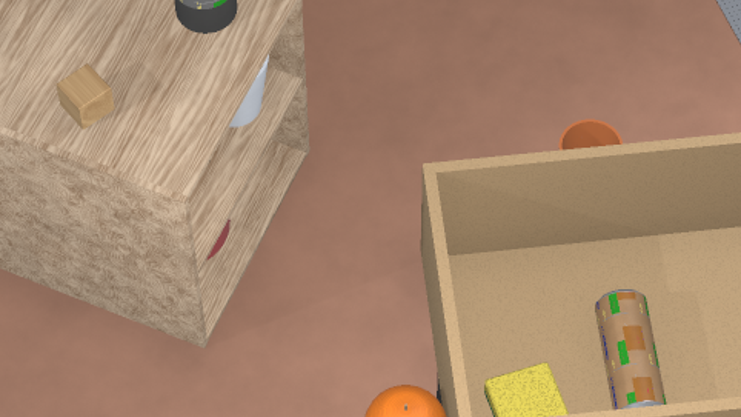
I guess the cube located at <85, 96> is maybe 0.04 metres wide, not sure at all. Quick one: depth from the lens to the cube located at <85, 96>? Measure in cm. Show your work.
Actual span: about 4.5 cm
Edge pixels: (65, 109), (105, 83)
Span in the image = sqrt((105 - 65)^2 + (109 - 83)^2) = 48 px
Focal length: about 2460 px
Depth = focal length * actual span / span in the image = 2460 * 4.5 / 48 = 230.6 cm
